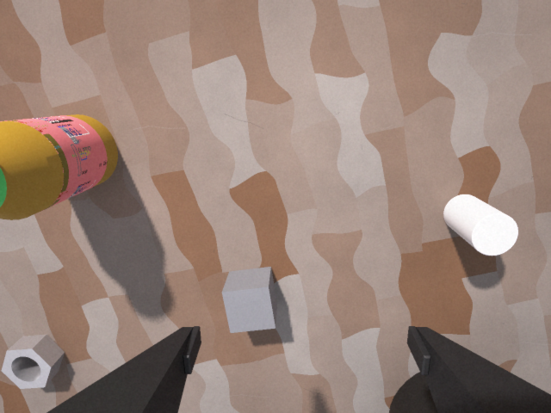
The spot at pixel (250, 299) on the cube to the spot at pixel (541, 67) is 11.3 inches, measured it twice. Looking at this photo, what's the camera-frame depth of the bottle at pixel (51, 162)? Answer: About 9.3 inches
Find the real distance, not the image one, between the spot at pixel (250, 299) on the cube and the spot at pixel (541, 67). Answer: 11.3 inches
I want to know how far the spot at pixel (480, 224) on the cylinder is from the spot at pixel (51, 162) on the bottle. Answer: About 11.3 inches
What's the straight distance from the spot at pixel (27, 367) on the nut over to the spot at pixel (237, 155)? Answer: About 11.7 inches
